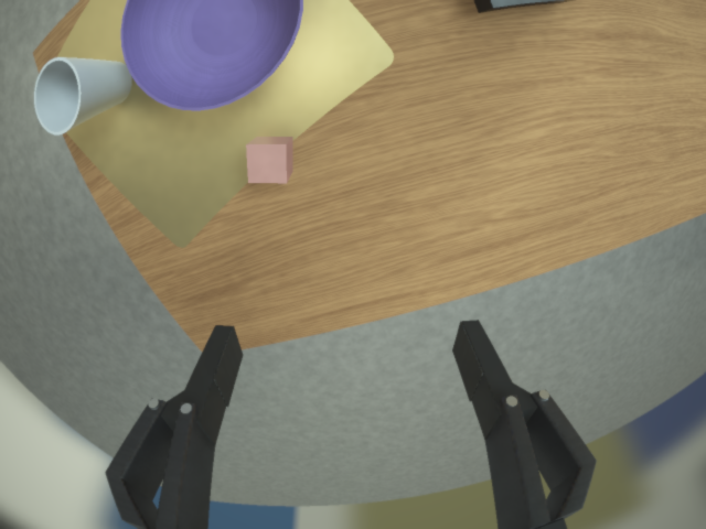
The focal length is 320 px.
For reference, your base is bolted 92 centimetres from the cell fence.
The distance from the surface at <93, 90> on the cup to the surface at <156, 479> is 33.2 centimetres.
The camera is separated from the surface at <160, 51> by 24 centimetres.
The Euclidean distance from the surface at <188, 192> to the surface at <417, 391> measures 175 centimetres.
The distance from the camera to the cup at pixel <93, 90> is 20.3 centimetres.
